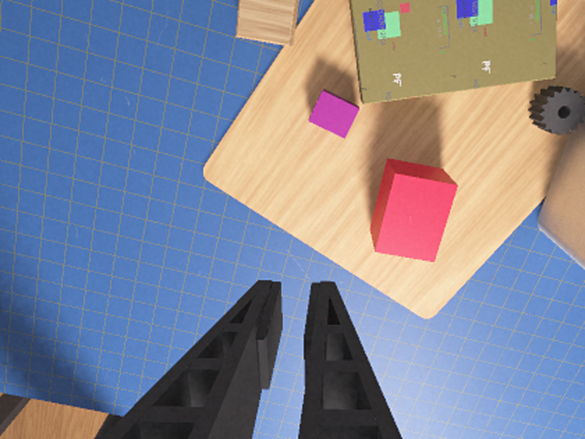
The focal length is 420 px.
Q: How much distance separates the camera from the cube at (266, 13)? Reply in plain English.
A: It's 25.5 centimeters away.
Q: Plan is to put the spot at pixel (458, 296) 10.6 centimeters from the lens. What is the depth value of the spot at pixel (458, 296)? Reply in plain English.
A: 37 centimeters.
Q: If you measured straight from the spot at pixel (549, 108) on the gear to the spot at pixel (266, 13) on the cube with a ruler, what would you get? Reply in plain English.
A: Looks like 20.9 centimeters.
